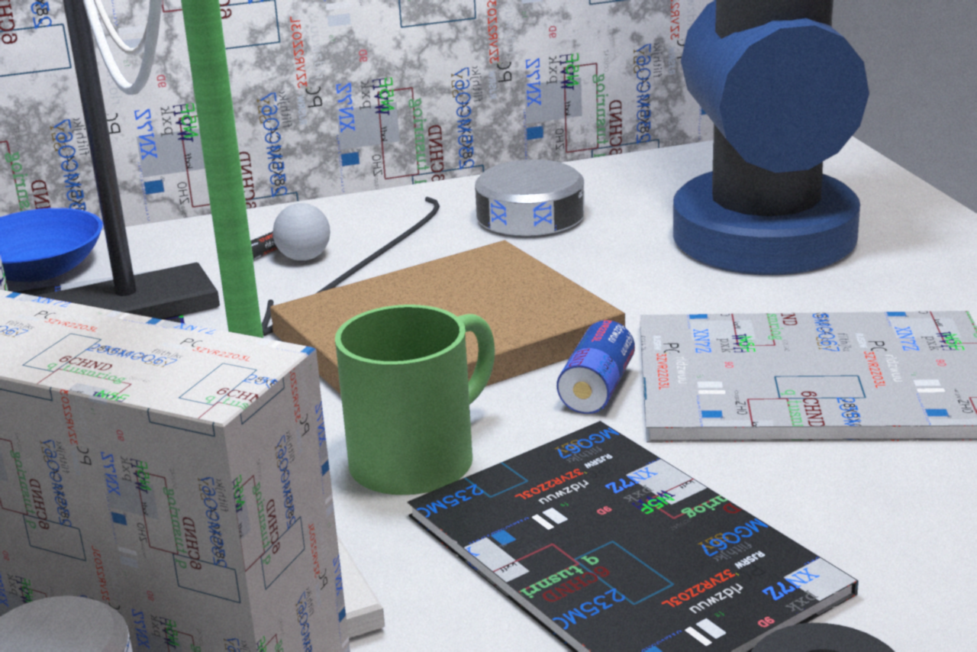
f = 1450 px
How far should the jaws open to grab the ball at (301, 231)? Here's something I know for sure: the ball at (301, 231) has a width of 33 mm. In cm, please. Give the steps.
Physical size ≈ 3.3 cm (given)
So the width is 3.3 cm.
